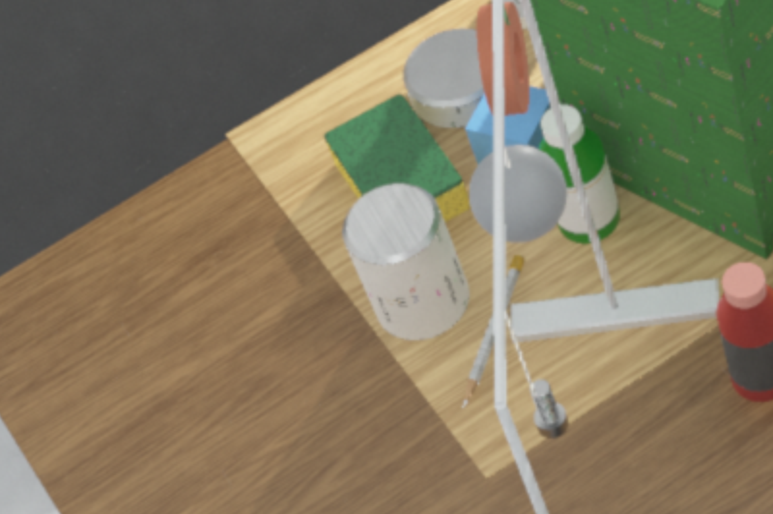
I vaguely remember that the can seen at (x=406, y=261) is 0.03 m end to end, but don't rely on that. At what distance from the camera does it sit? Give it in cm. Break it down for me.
Physical span ≈ 12.4 cm
Opposite edges: (377, 188), (436, 335)
Apparent span = sqrt((436 - 377)^2 + (335 - 188)^2) = 158 px
Focal length ≈ 2290 px
Distance from the camera = focal length * physical span / apparent span = 2290 * 12.4 / 158 = 179.7 cm
